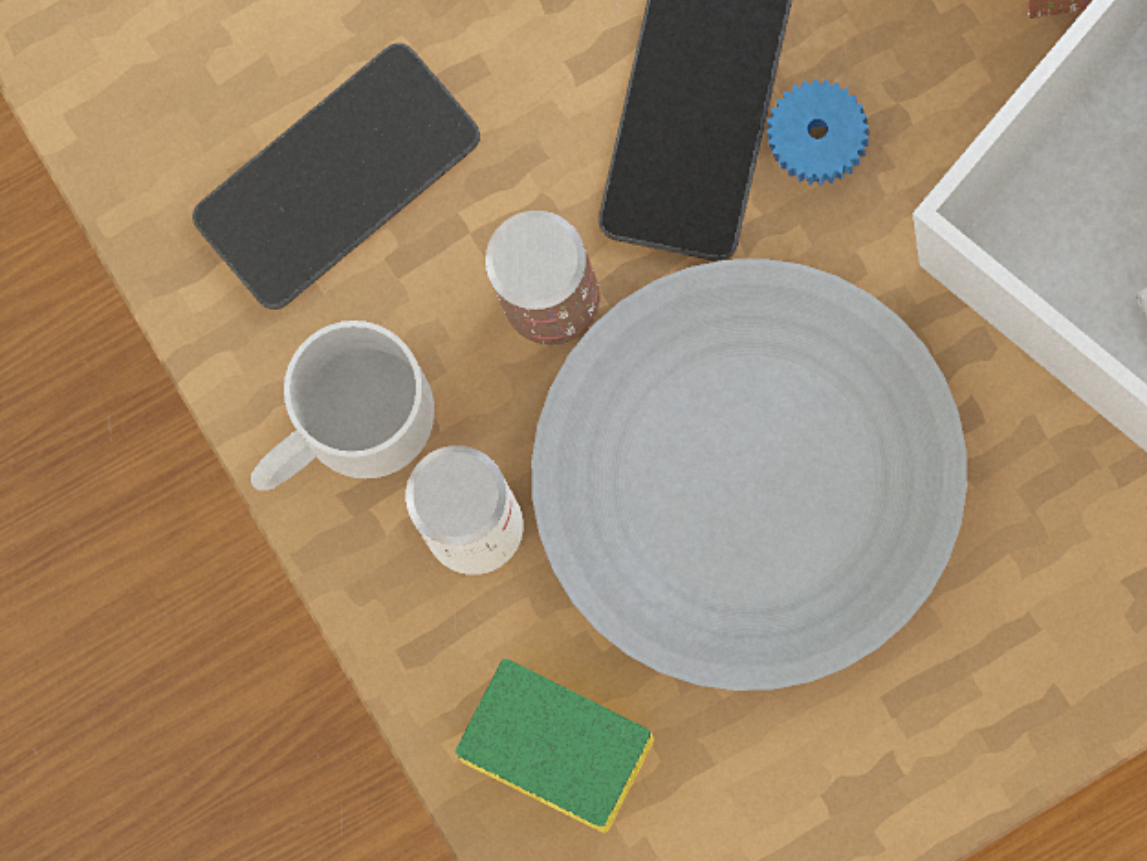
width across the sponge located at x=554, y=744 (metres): 0.06
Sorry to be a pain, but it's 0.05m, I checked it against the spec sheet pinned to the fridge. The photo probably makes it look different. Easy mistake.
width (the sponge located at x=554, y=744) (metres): 0.05
